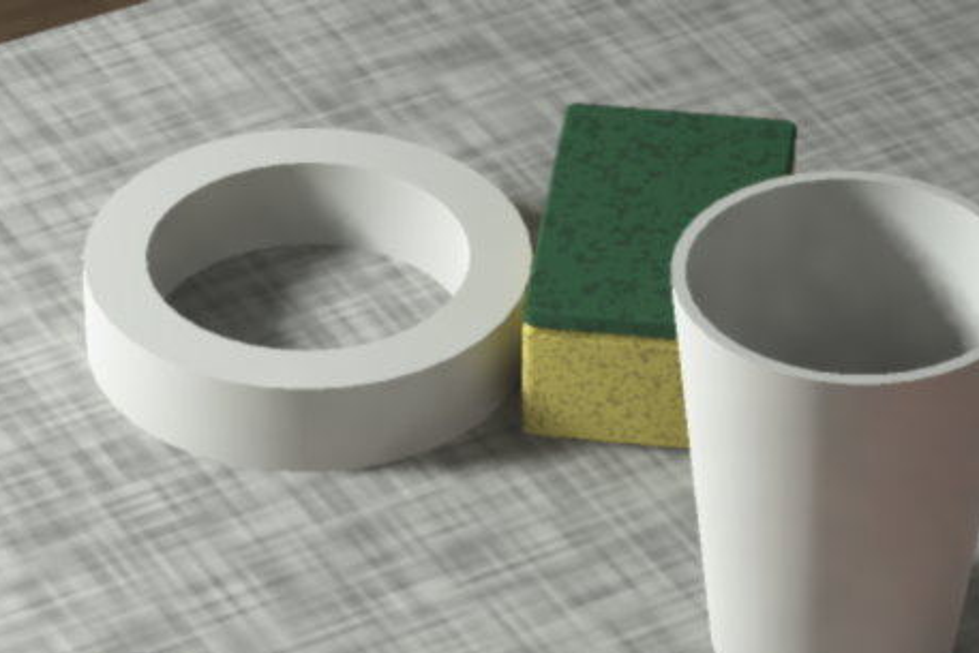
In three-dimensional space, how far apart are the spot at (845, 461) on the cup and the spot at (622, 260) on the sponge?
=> It comes to 139mm.
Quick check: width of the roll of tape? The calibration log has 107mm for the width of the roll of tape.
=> I'll go with the given 107mm.
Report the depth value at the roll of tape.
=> 1340mm from the camera.
